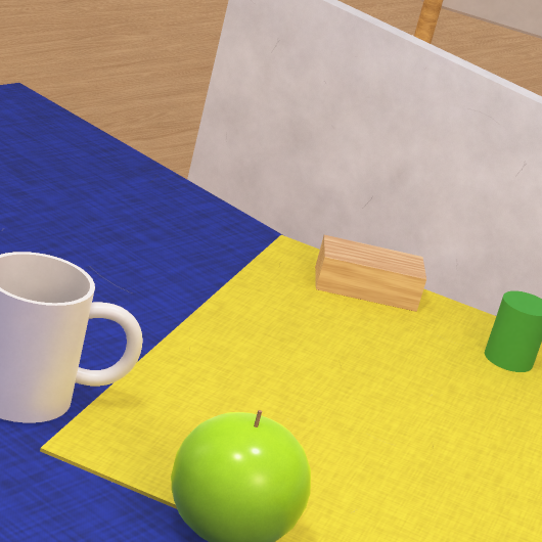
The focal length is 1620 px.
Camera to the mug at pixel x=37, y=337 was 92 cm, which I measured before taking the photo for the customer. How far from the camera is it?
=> 92 cm.
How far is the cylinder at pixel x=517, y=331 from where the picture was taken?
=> 114.1 cm.
